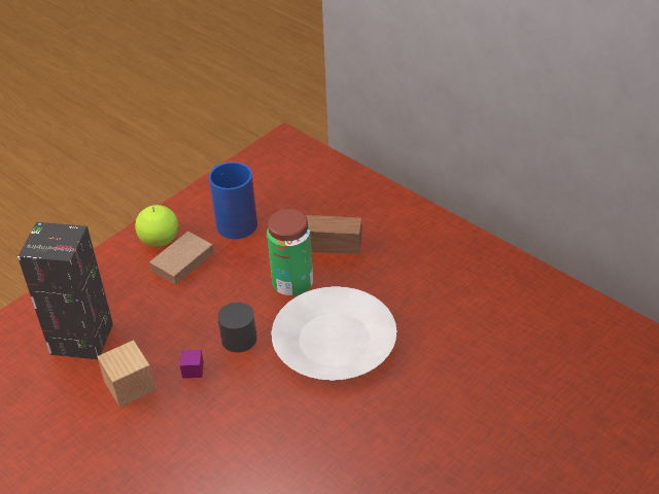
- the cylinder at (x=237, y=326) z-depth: 148 cm.
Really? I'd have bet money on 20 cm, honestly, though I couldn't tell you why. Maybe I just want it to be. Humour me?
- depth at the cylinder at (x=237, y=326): 148 cm.
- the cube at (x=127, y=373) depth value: 142 cm.
